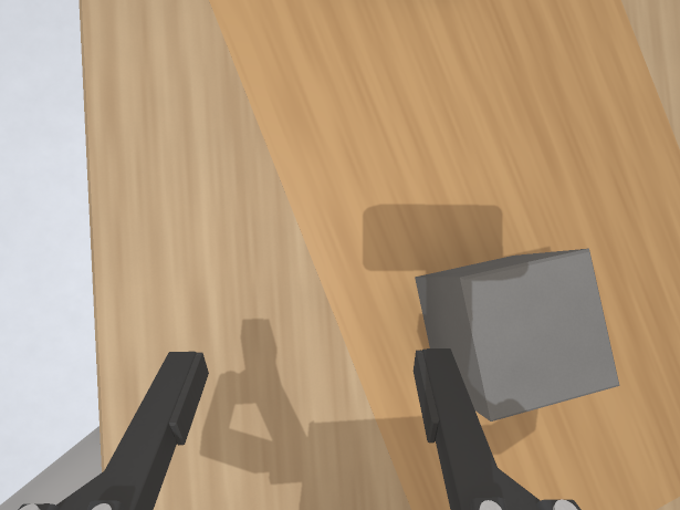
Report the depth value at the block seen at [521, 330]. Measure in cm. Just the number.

13.9

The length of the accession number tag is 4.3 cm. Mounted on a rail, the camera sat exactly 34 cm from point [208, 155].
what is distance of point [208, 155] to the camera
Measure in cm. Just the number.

34

